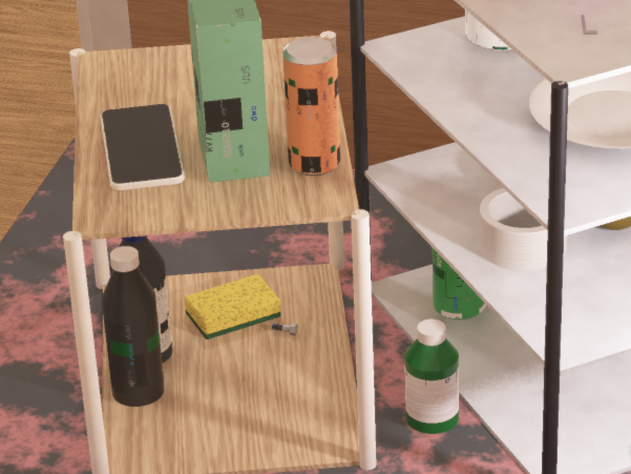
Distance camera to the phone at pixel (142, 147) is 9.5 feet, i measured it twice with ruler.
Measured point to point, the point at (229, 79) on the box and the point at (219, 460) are 1.8 feet apart.
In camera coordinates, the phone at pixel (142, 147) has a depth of 9.5 feet.
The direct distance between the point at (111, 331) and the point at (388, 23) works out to 3.5 feet.
